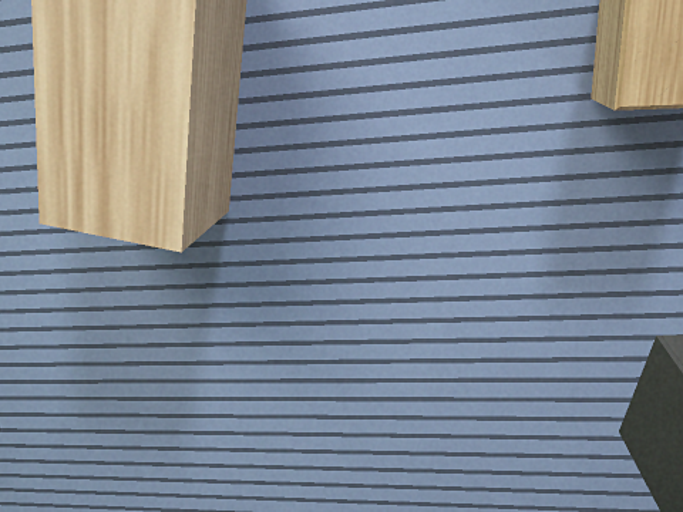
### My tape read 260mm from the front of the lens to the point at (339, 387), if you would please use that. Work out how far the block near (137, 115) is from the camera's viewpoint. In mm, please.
Roughly 183mm

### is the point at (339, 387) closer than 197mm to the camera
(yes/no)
No

